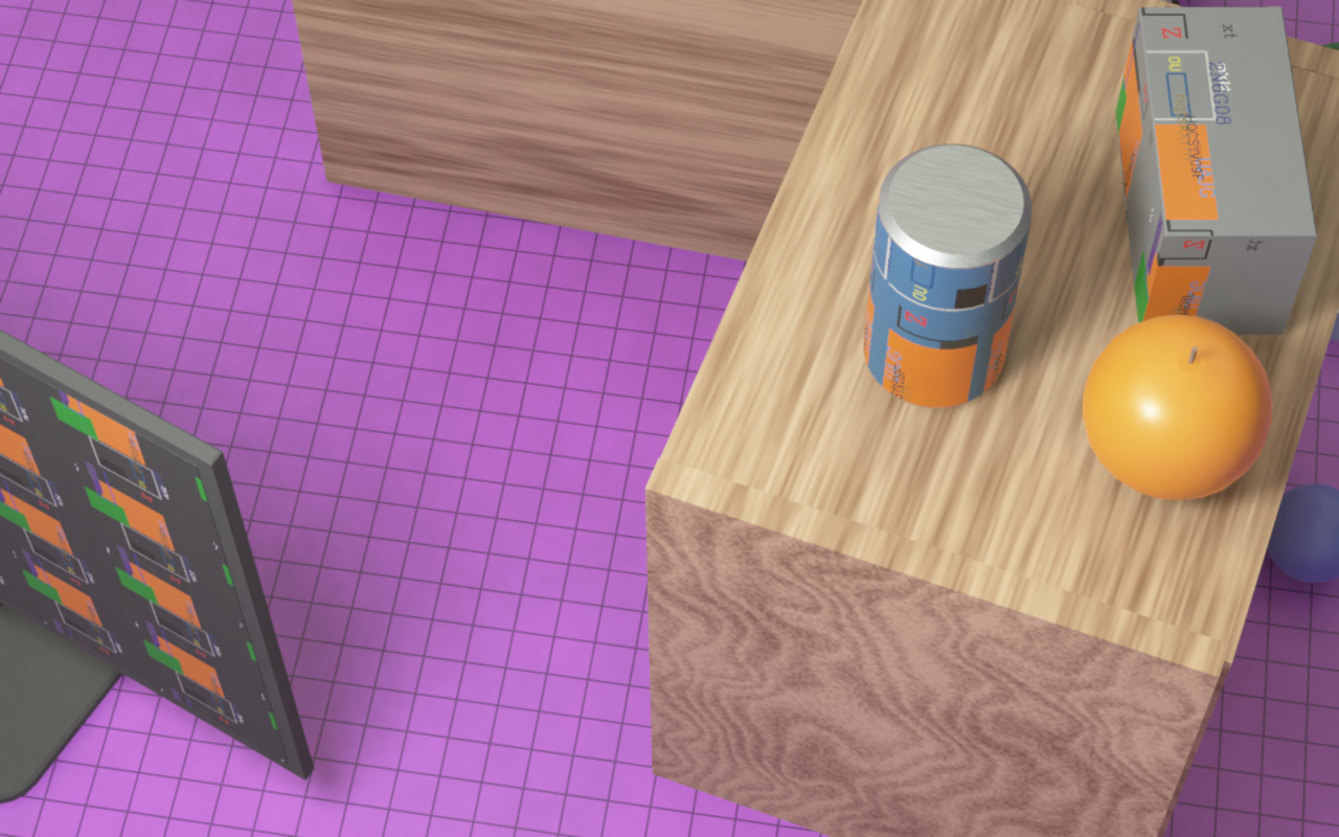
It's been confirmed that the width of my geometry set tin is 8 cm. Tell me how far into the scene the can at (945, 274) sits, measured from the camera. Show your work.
True size ≈ 6.4 cm
Opposite edges: (872, 263), (1017, 288)
Size in pixels = √((1017 − 872)² + (288 − 263)²) = 147 px
Focal length ≈ 2670 px
Distance = focal length × true size ÷ size in pixels = 2670 × 6.4 ÷ 147 = 116.2 cm
